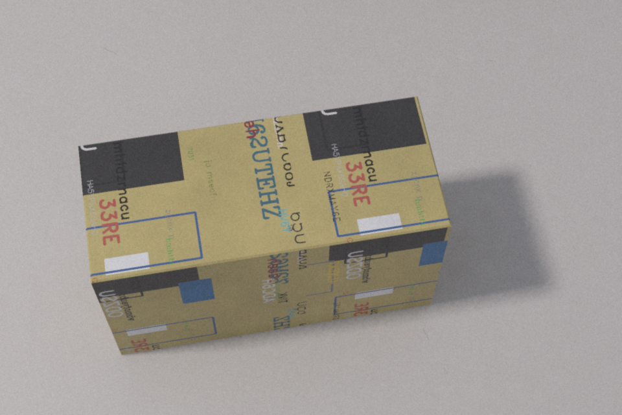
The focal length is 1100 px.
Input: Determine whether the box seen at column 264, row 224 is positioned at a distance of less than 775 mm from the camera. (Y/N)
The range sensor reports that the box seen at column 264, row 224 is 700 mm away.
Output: Y.
